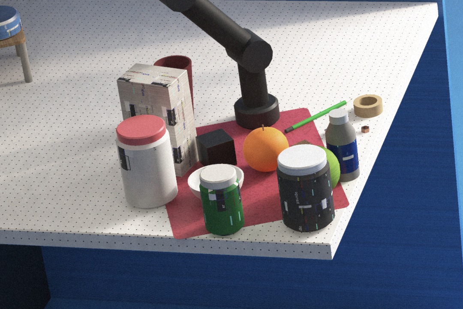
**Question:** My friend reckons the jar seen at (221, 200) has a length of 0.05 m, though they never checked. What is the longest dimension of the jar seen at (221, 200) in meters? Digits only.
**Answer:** 0.11

